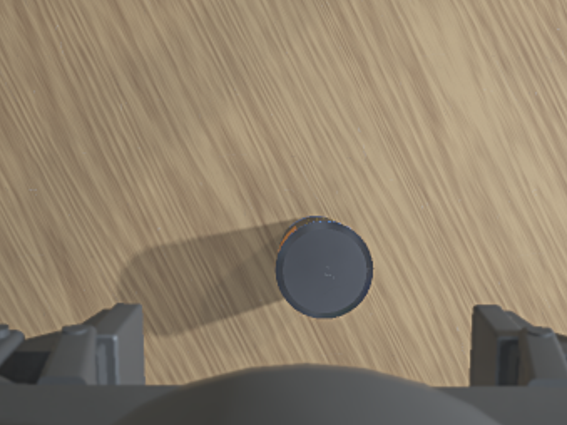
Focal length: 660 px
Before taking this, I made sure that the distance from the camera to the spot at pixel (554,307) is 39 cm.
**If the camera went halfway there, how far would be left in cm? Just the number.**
19.5

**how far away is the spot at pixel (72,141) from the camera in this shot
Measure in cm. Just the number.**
39.1

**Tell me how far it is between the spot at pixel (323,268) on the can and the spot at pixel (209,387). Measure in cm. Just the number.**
23.6

